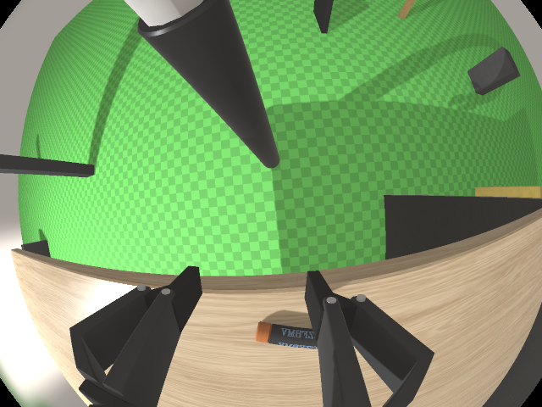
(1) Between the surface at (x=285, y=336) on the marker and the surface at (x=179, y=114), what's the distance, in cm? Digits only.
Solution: 124.7
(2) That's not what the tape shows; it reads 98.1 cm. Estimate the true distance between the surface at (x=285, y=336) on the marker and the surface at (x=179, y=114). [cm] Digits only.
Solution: 98.1
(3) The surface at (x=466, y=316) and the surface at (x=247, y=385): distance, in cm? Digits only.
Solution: 17.3
